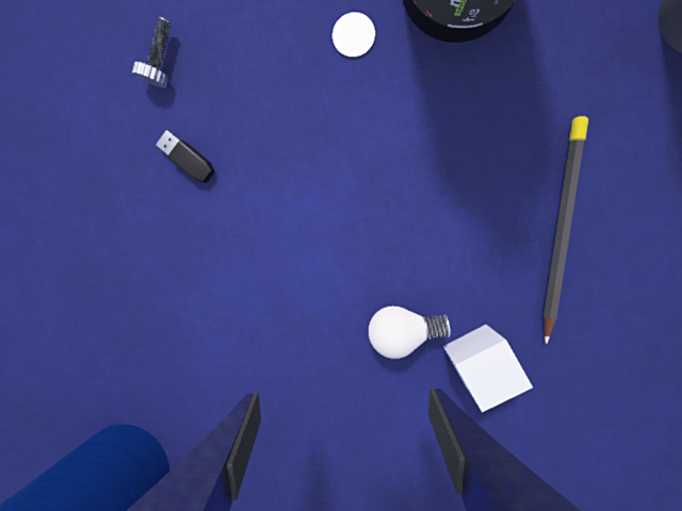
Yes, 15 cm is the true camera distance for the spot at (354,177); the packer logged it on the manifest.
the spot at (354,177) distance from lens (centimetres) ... 15
